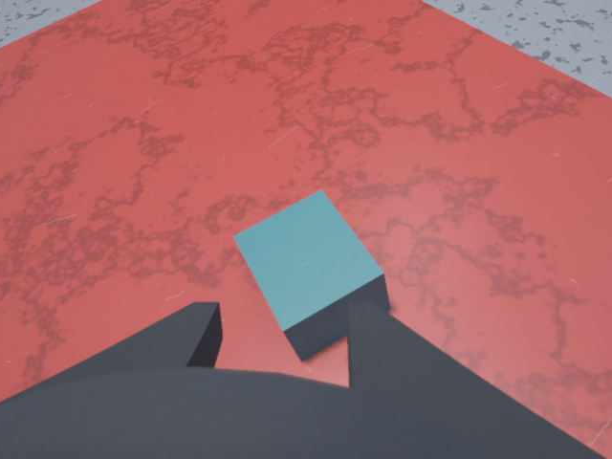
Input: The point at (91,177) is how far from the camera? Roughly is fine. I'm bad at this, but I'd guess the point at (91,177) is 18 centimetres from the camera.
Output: 22 centimetres
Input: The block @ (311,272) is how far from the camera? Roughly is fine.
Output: 14 centimetres
